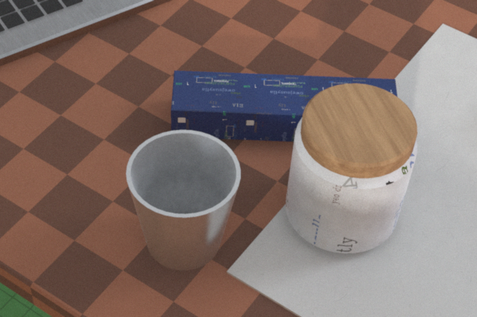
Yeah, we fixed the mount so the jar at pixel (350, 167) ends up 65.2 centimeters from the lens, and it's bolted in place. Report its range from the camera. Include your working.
Depth = 65.2 cm (your figure)
Answer: 65.2 cm
